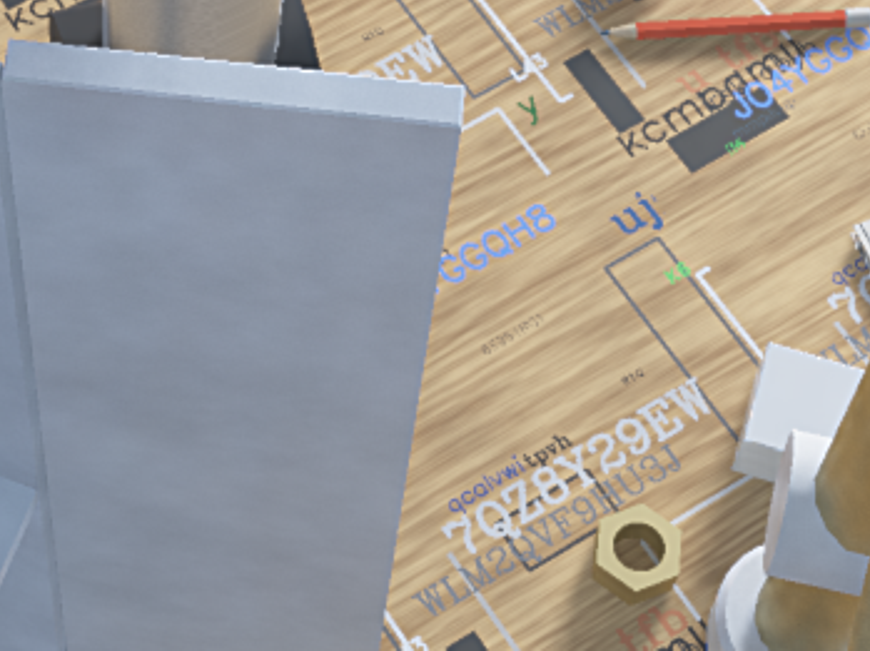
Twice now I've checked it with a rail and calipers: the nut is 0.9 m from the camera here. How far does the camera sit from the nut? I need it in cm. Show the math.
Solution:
Distance from the camera = 90.0 cm (as stated)
No estimate is needed, so the answer is 90.0 cm.
